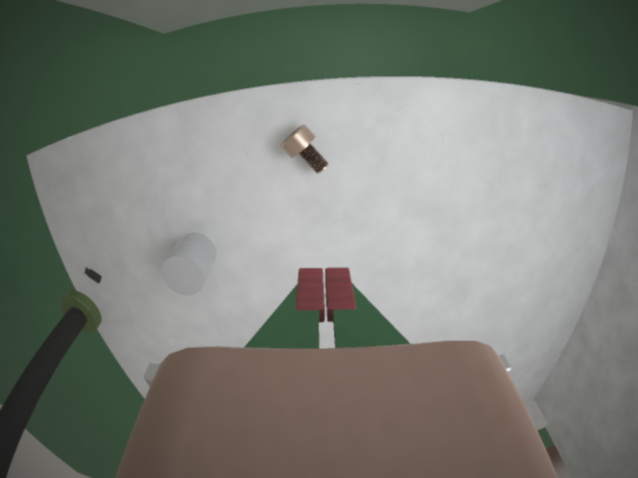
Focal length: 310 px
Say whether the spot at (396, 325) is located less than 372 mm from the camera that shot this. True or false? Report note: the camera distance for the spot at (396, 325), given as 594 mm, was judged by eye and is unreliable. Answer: False
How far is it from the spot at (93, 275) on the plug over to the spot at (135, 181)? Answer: 194 mm
